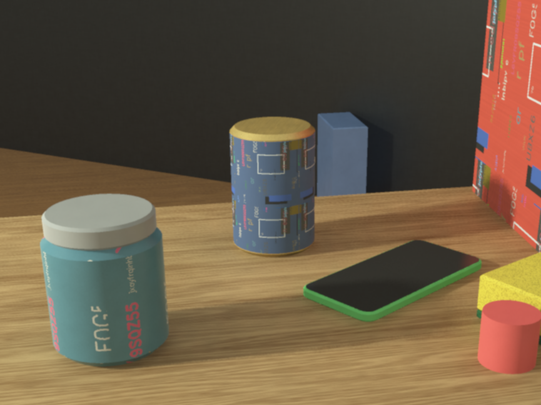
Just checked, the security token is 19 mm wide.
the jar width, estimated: 77 mm
